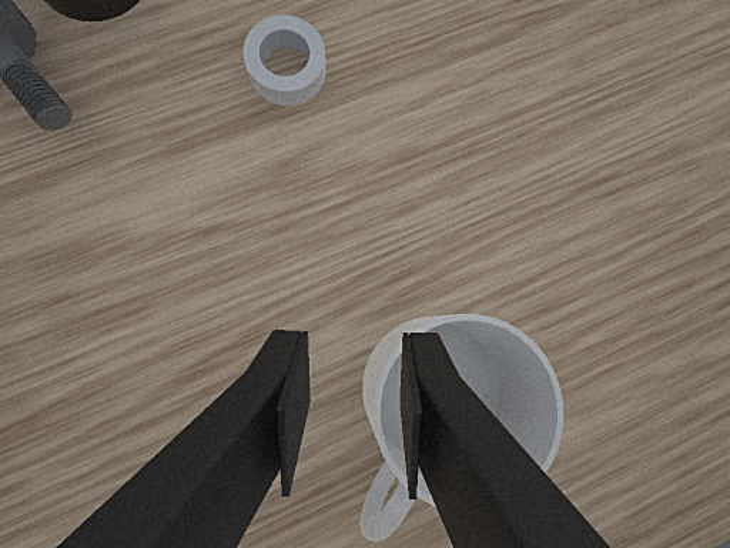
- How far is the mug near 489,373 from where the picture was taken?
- 11.1in
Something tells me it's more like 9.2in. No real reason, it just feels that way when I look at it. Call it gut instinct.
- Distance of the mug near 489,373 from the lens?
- 11.1in
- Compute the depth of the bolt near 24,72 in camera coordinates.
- 10in
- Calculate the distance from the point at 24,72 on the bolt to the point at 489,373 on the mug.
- 13in
